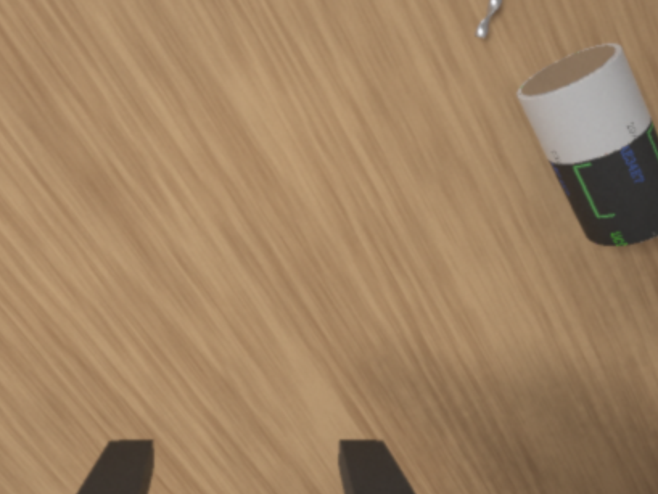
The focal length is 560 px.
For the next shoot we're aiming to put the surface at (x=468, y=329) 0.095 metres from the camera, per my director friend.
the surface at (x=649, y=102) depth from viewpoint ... 0.18 metres
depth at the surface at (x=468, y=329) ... 0.198 metres
